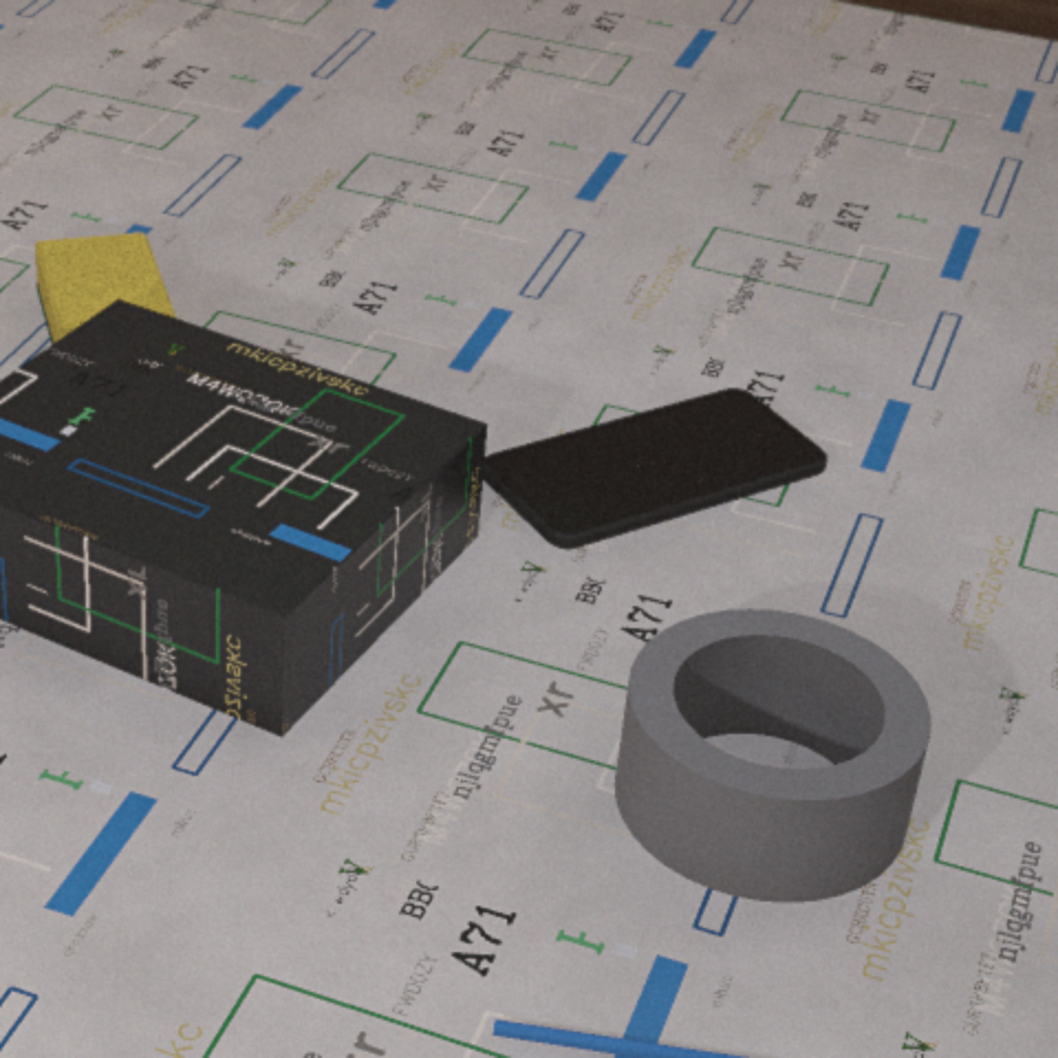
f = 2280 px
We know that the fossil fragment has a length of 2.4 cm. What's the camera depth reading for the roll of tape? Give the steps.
Physical size ≈ 10.4 cm
Edges: (622, 731), (918, 780)
Size in the image = √((918 − 622)² + (780 − 731)²) = 300 px
Distance from the camera = focal length × physical size / size in the image = 2280 × 10.4 / 300 = 79.0 cm
